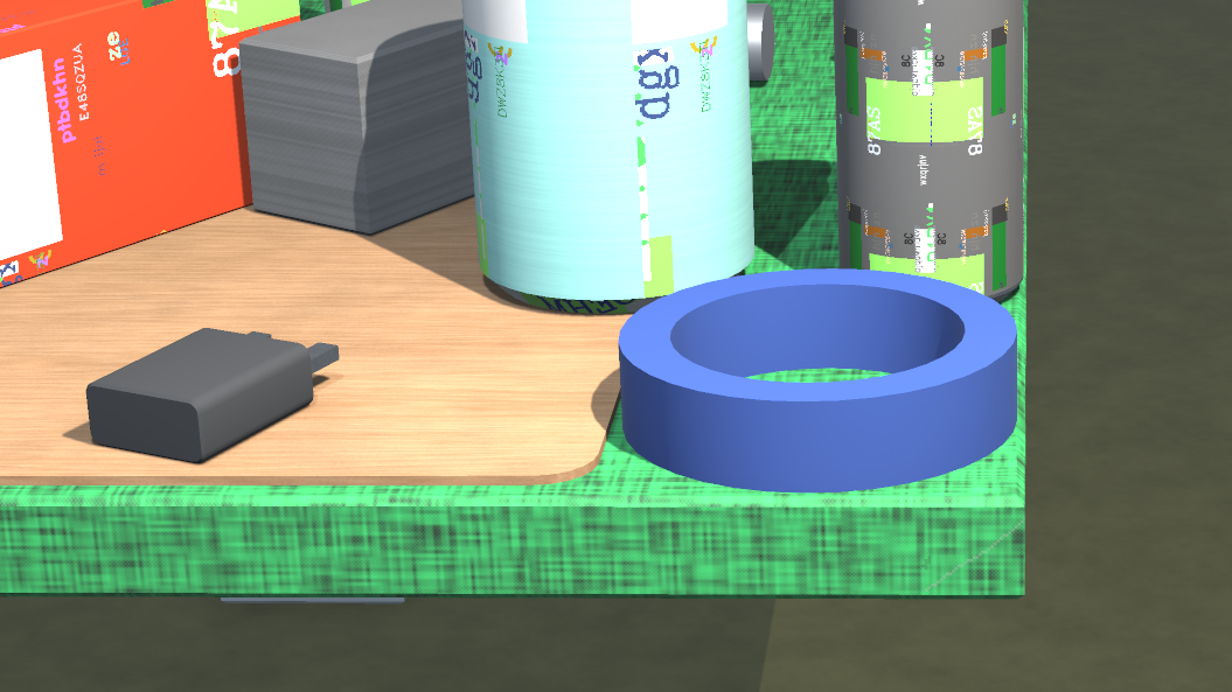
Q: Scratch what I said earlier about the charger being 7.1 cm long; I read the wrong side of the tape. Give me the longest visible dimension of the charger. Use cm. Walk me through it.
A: Depth ≈ 84.1 cm
Opposite edges: (100, 445), (303, 345)
Apparent size = √((303 − 100)² + (445 − 345)²) = 226 px
Focal length ≈ 3260 px
True size = depth × apparent size / focal length = 84.1 × 226 / 3260 = 5.8 cm
